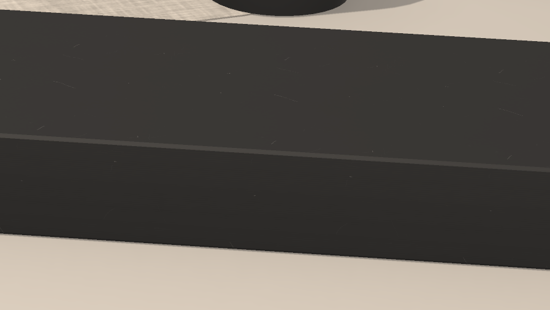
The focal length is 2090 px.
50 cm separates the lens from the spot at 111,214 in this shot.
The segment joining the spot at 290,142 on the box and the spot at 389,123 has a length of 3 cm.
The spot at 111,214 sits 50 cm from the camera.
